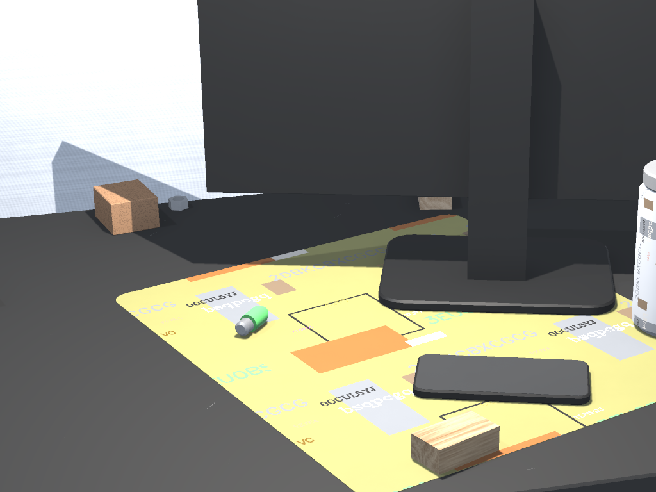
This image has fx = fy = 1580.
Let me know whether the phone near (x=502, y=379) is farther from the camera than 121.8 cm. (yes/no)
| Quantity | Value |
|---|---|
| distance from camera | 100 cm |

No

